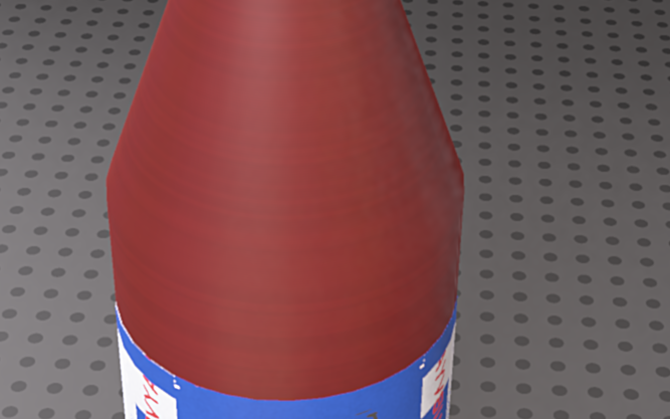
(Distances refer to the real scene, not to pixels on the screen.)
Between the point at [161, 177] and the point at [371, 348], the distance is 43 millimeters.
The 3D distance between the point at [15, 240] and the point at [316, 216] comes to 254 millimeters.
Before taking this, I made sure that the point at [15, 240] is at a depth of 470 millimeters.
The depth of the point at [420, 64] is 245 millimeters.
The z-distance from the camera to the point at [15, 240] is 470 millimeters.
